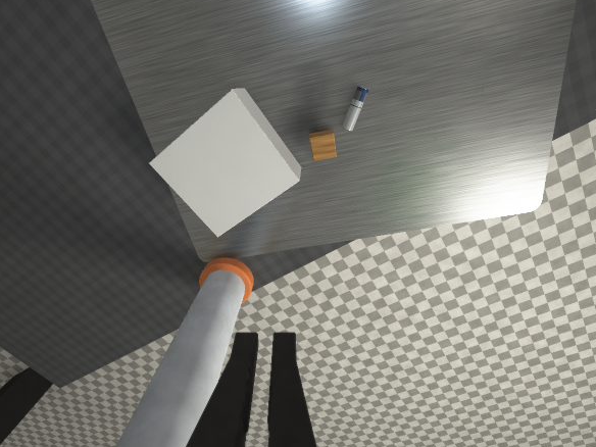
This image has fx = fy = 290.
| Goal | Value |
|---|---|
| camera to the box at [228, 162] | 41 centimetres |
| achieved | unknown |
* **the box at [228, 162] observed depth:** 34.3 centimetres
